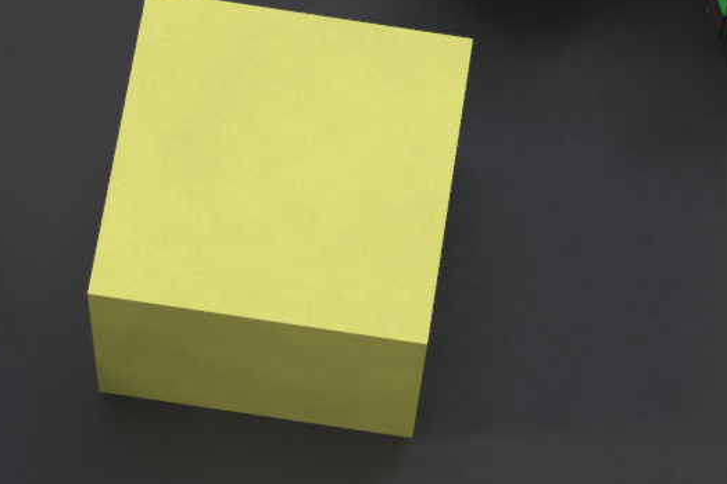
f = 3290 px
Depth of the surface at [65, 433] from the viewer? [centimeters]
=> 49.5 centimeters.
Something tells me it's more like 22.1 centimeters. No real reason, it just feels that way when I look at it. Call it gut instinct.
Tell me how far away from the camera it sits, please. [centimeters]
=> 49.5 centimeters.
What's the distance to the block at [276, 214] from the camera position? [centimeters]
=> 46.3 centimeters.
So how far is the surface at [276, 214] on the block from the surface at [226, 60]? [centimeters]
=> 2.5 centimeters.
